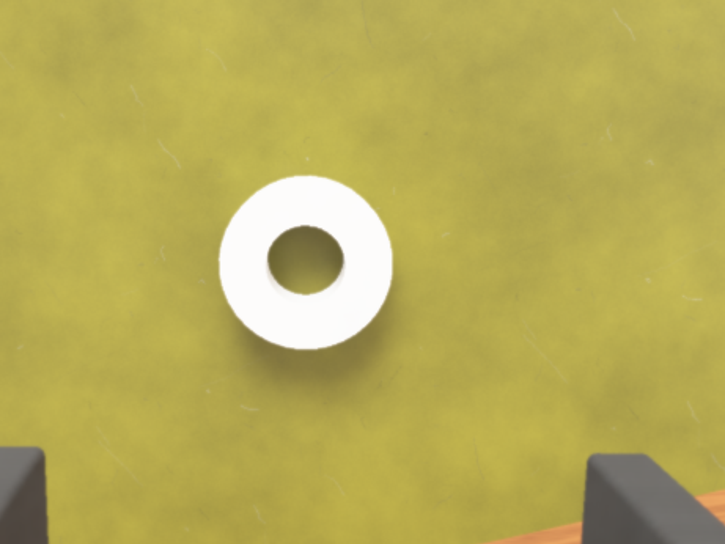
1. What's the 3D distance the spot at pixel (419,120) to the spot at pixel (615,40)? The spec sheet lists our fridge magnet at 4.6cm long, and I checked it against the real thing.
8.2cm
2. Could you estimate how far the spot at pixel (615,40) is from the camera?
34cm
